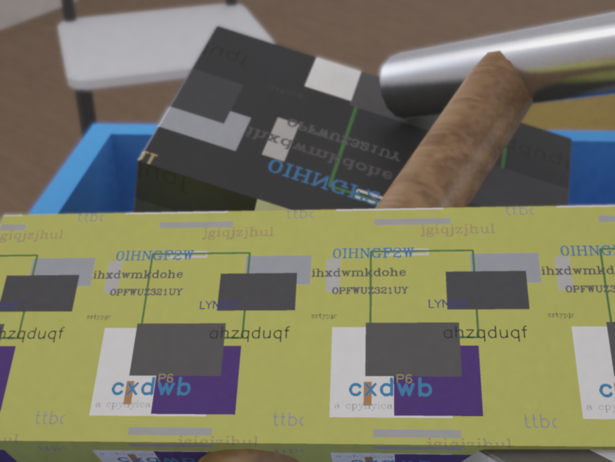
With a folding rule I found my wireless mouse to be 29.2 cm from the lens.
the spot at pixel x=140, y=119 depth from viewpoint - 276.6 cm
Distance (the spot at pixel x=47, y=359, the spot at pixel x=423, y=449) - 10.7 cm
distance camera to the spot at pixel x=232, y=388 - 24.7 cm
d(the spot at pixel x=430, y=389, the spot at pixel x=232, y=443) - 5.4 cm
